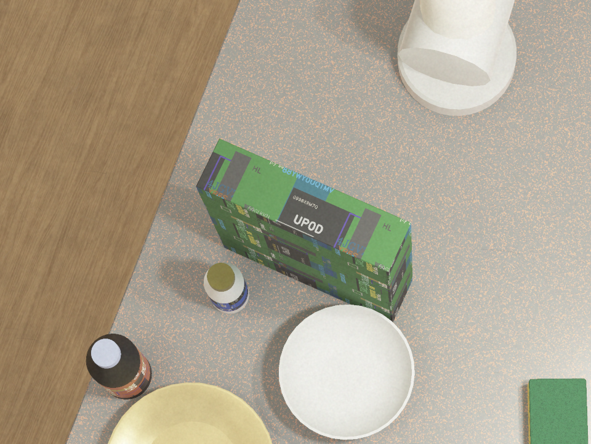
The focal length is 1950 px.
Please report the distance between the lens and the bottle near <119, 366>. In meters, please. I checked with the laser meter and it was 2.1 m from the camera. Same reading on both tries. 2.1
